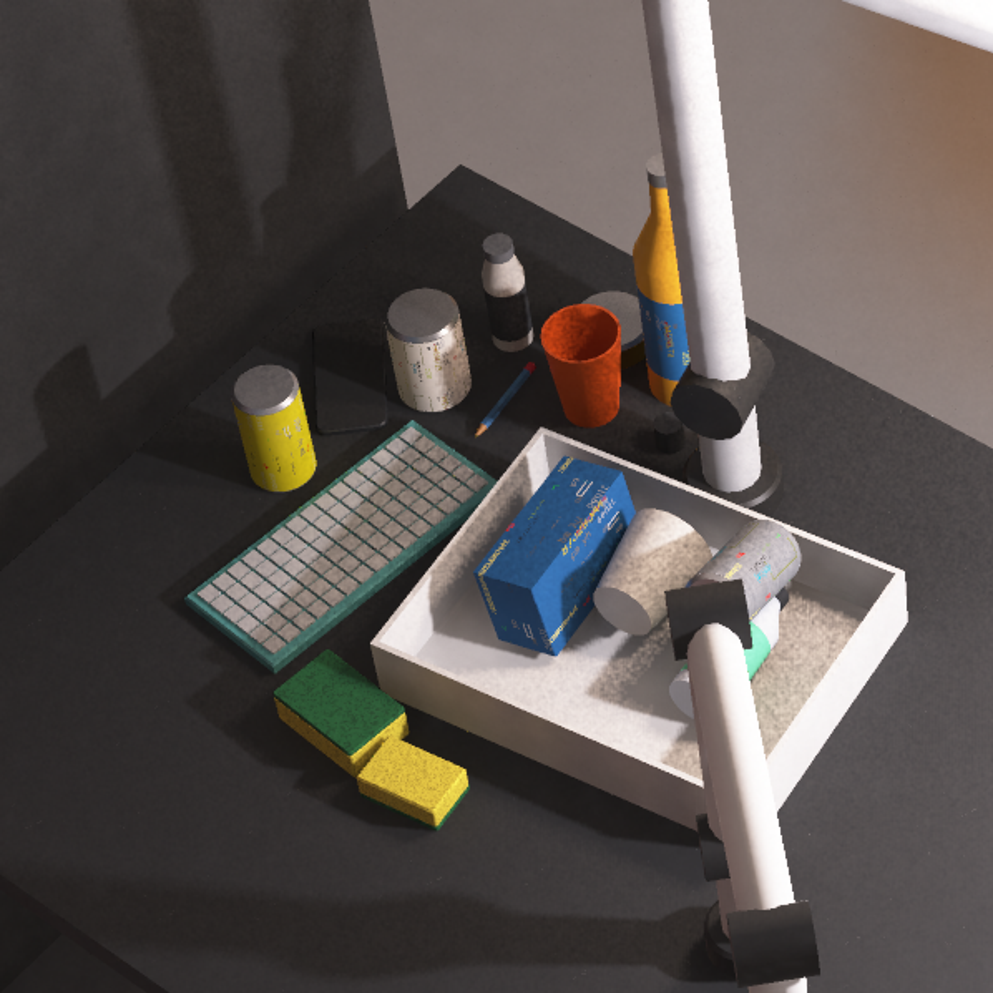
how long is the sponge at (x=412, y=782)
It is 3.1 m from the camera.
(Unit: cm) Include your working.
Distance = 310.0 cm (as stated)
Opposite edges: (367, 762), (456, 803)
Apparent size = √((456 - 367)² + (803 - 762)²) = 98 px
Focal length ≈ 3880 px
Real size = distance × apparent size / focal length = 310.0 × 98 / 3880 = 7.8 cm
